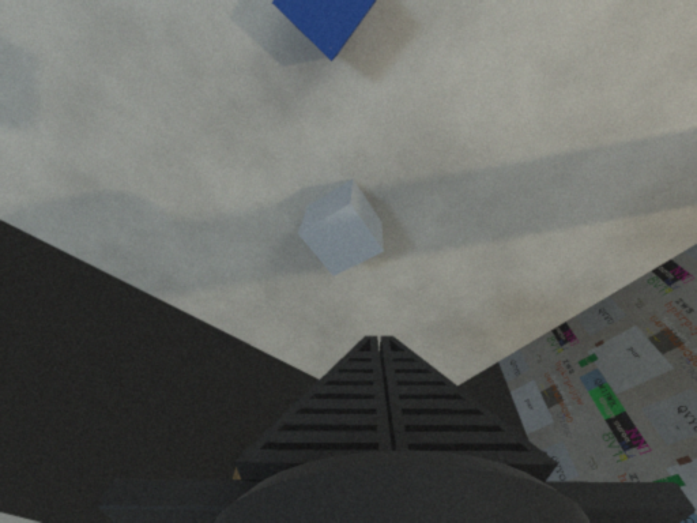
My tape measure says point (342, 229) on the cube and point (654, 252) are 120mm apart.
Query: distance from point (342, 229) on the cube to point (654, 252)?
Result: 120mm.
